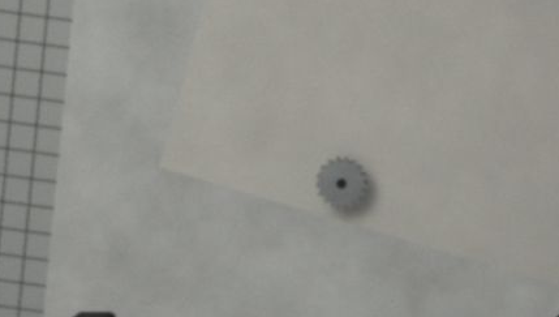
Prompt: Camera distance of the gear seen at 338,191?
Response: about 44.6 cm

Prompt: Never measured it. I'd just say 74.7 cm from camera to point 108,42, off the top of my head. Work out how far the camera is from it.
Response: about 46.8 cm

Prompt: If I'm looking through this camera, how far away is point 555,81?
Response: about 43.5 cm

